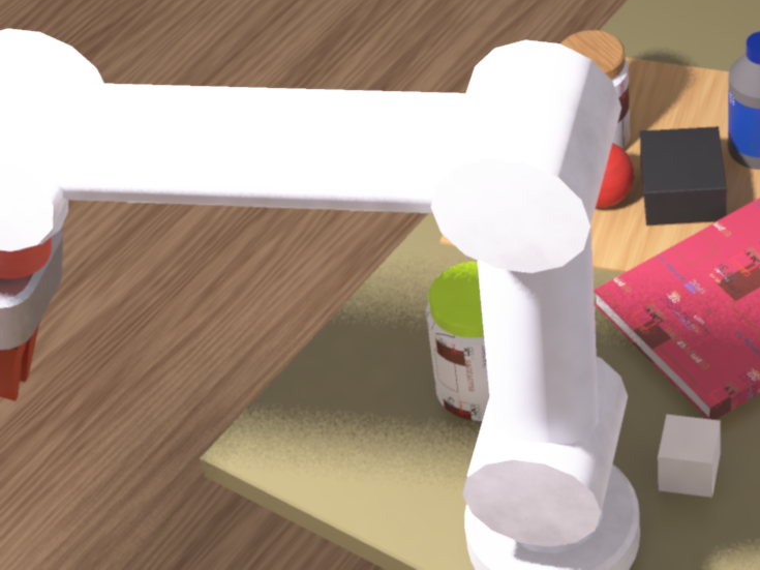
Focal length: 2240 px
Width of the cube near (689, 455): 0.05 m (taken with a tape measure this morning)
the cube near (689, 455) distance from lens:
1.9 m
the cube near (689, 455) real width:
0.05 m
